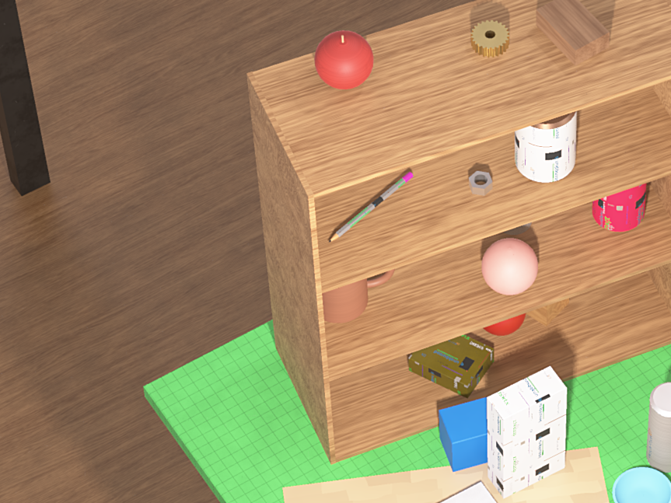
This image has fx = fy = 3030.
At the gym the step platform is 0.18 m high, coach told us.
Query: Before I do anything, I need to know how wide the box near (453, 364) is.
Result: Probably around 0.08 m.
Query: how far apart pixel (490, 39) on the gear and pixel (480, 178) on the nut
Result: The distance is about 0.2 m.
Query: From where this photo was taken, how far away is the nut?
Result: Roughly 3.68 m.
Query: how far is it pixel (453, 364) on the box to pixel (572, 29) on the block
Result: Somewhere around 0.57 m.
